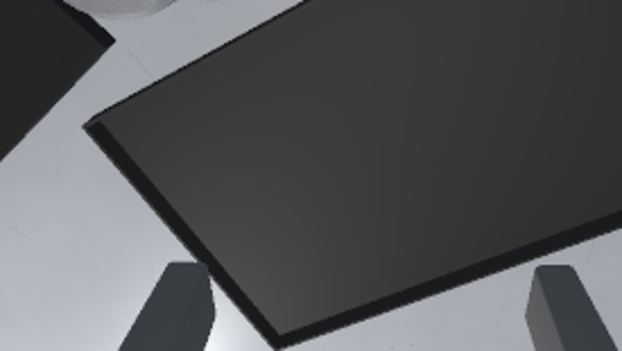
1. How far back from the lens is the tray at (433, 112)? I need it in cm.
around 30.9 cm
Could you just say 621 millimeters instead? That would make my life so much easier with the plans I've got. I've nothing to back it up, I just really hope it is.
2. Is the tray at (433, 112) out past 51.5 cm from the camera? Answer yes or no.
no
